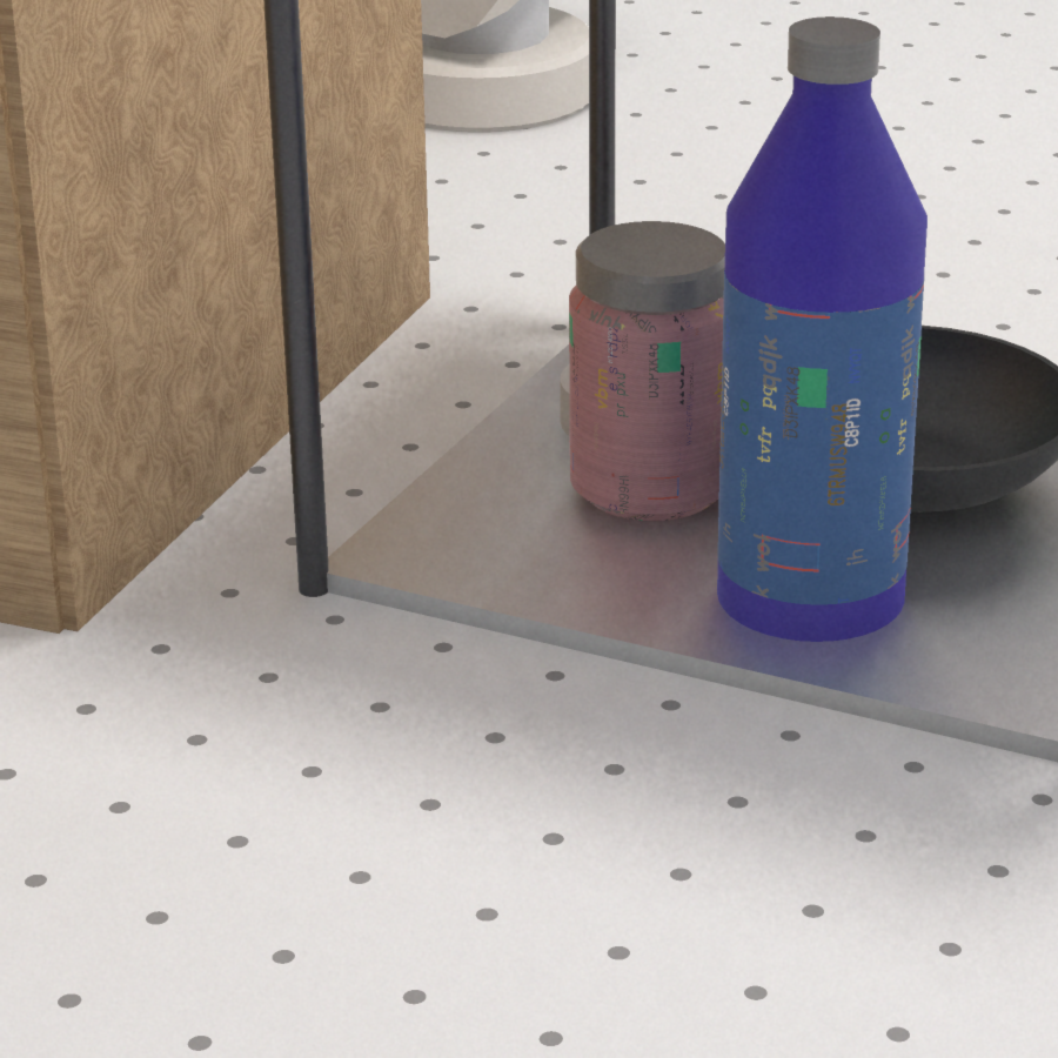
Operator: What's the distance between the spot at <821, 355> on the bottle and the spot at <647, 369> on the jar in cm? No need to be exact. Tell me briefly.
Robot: Roughly 11 cm in a straight line.
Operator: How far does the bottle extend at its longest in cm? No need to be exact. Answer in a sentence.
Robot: It's 22 cm long.
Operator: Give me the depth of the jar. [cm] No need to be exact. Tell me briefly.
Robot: Approximately 100 cm.
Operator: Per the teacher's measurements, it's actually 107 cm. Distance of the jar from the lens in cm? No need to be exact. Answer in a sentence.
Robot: No need to estimate: it's 107 cm.
